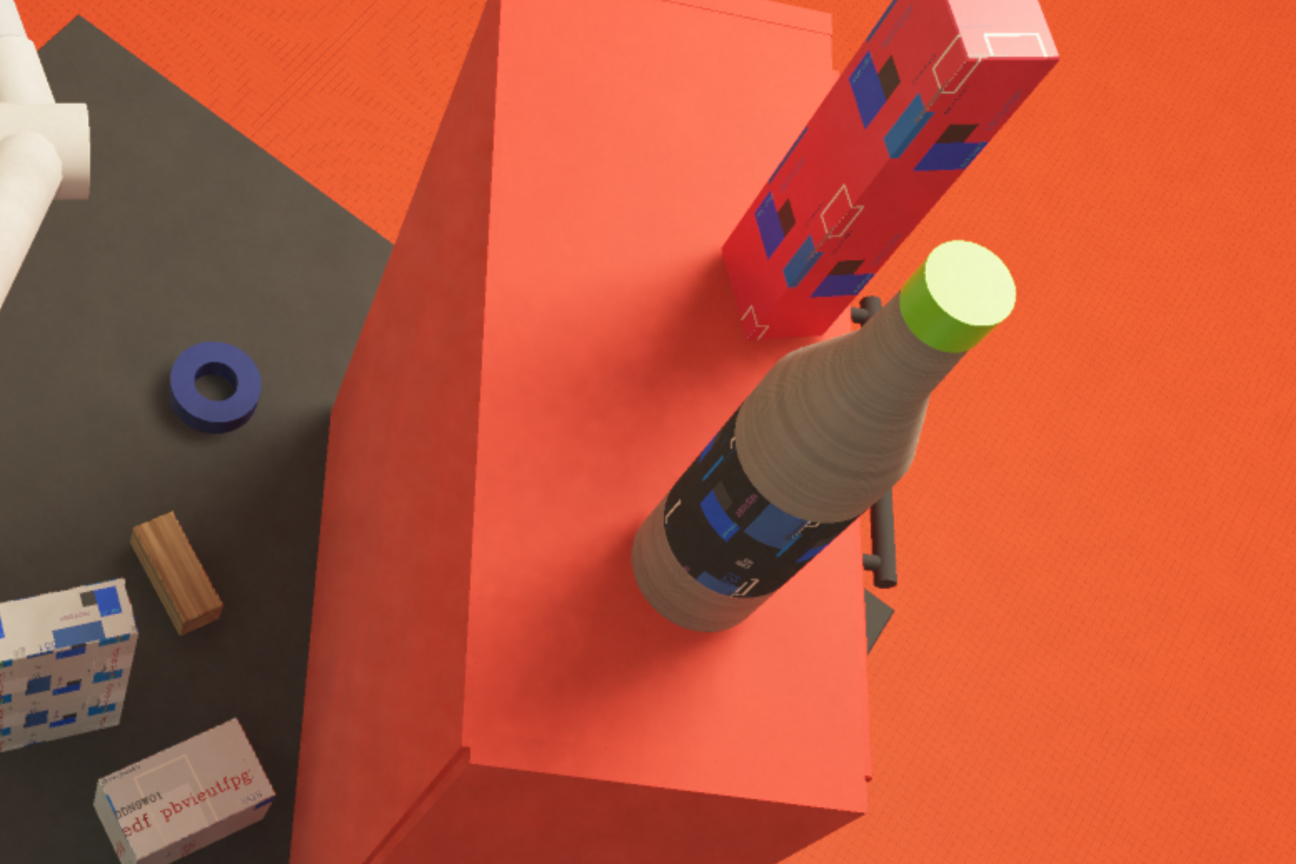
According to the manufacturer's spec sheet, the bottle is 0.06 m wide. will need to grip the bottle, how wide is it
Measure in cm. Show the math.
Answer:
True span = 6.0 cm (as stated)
No estimate is needed, so the answer is 6.0 cm.
